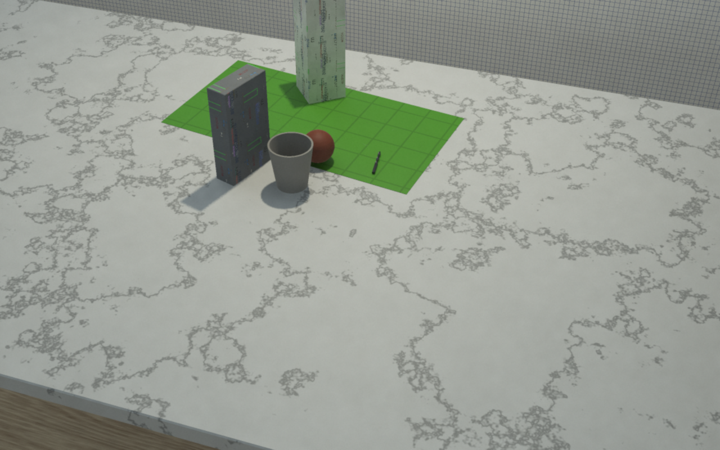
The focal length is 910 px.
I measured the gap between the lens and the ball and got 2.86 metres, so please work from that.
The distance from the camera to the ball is 2.86 metres.
